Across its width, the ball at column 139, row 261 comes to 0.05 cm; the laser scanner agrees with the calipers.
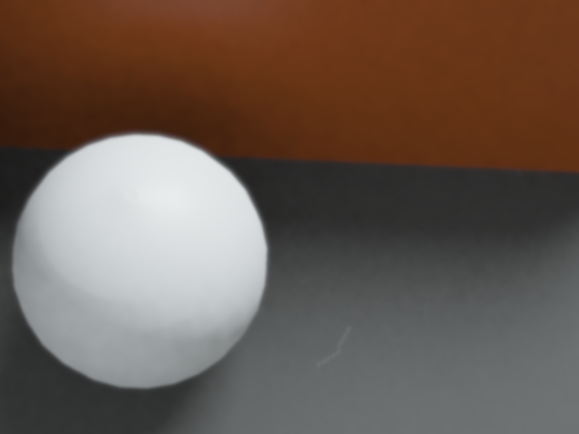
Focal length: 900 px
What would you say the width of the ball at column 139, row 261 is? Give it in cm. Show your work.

0.05 cm can't be right, so I'll go by the picture.
Depth ≈ 19.4 cm
Edge pixels: (38, 186), (240, 337)
Apparent size = sqrt((240 - 38)^2 + (337 - 186)^2) = 252 px
True size = depth * apparent size / focal length = 19.4 * 252 / 900 = 5.4 cm
